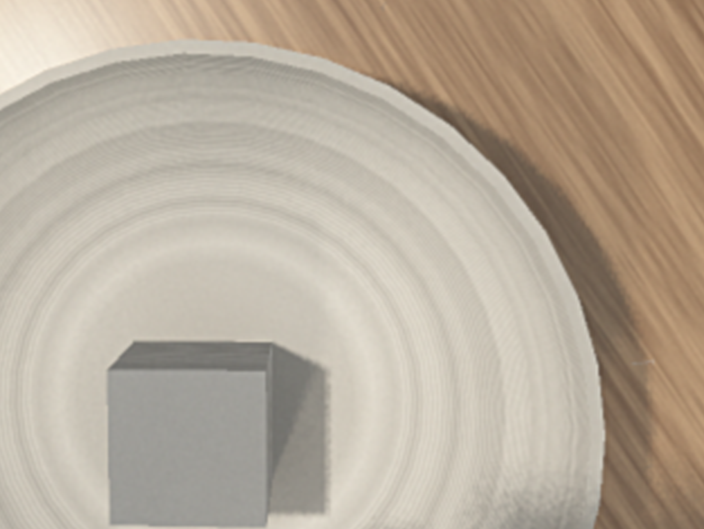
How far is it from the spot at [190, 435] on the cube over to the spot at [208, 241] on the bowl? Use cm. Roughly 5.4 cm in a straight line.
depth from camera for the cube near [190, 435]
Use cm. Roughly 23.7 cm from the viewpoint.
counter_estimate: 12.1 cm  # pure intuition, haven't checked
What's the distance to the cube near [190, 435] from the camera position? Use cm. I'd say 23.7 cm.
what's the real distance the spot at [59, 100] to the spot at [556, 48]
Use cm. I'd say 12.4 cm.
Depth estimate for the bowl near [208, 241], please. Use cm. It's roughly 26.8 cm from the lens.
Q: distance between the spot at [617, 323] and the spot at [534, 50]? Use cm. Looks like 7.2 cm.
